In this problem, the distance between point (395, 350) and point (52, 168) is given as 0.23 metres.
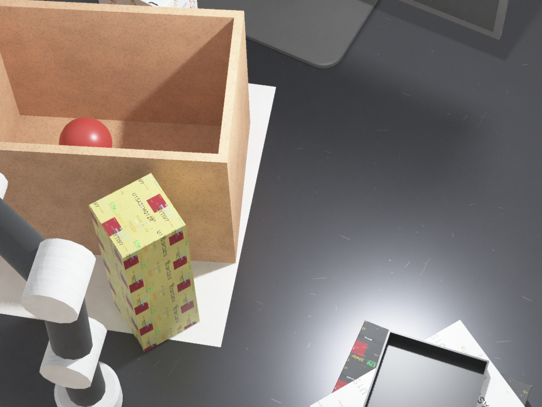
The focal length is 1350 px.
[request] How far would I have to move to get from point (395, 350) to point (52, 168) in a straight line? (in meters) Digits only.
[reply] 0.23
